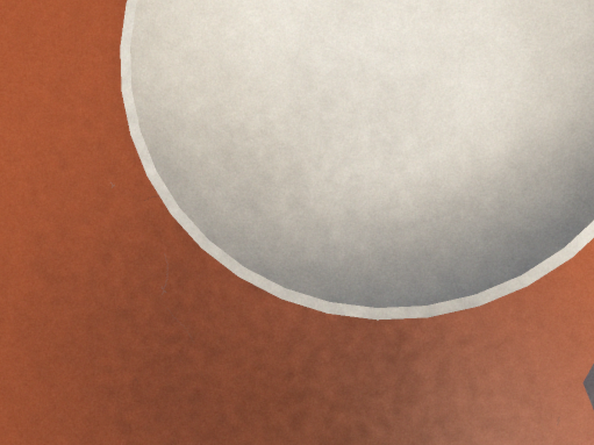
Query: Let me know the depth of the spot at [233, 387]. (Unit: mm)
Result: 193 millimeters
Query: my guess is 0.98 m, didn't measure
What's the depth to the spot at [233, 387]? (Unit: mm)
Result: 193 millimeters
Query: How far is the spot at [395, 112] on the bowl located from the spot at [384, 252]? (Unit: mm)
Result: 48 millimeters
